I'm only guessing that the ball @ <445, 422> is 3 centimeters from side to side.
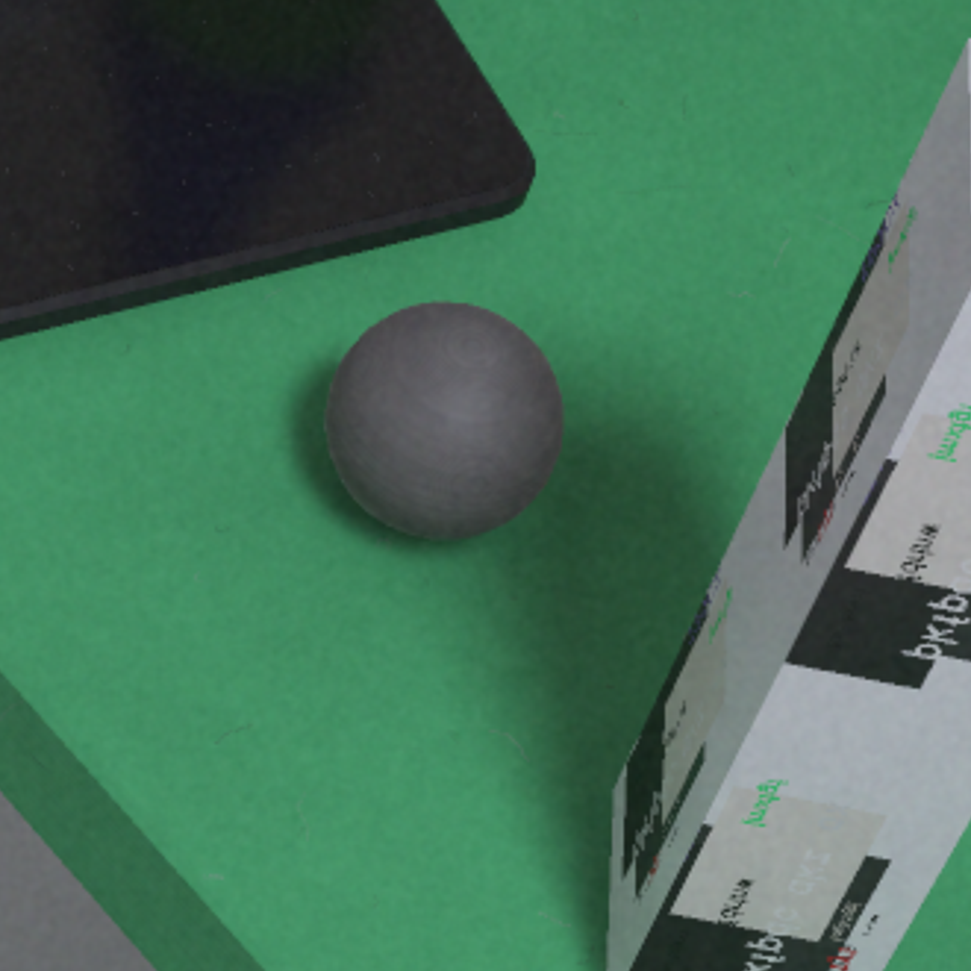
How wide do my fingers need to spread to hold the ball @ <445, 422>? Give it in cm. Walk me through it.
Distance ≈ 78.7 cm
Edge pixels: (328, 422), (563, 422)
Span in the image = 563 - 328 = 235 px
Focal length ≈ 4780 px
Real span = distance · span in the image / focal length = 78.7 · 235 / 4780 = 3.9 cm
